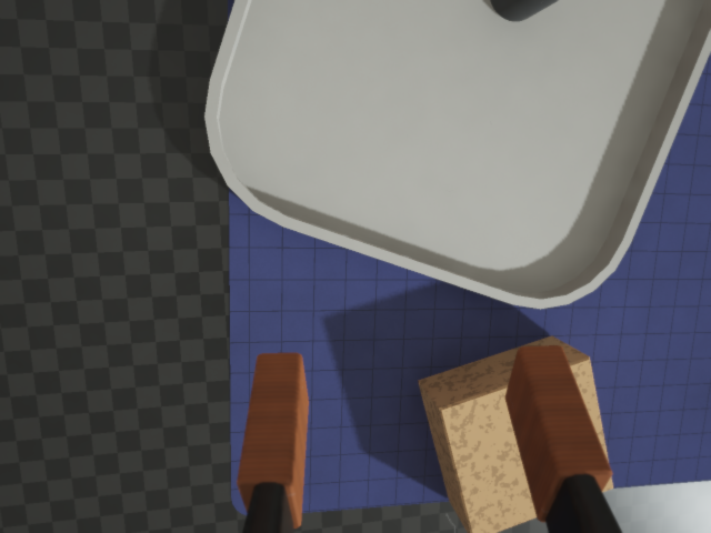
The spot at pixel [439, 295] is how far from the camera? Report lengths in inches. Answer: 8.9 inches
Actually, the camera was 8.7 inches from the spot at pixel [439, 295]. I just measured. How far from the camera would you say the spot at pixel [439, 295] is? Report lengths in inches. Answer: 8.7 inches
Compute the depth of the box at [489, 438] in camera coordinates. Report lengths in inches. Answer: 8 inches
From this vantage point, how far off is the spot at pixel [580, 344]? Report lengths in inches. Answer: 9.3 inches
